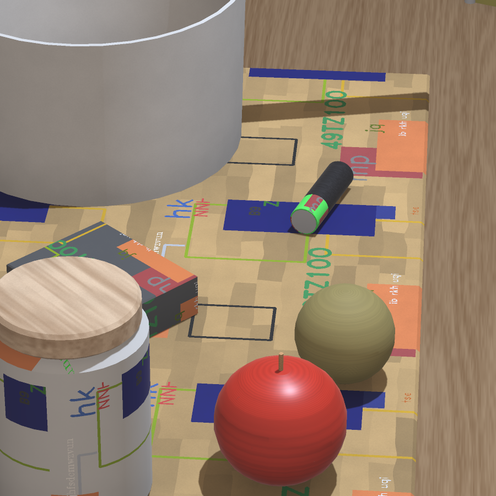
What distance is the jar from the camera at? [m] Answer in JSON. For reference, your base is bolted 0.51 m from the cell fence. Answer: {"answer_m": 1.27}
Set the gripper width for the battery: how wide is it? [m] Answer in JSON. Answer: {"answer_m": 0.02}
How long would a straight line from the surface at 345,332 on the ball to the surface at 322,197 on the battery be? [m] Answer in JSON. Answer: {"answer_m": 0.2}
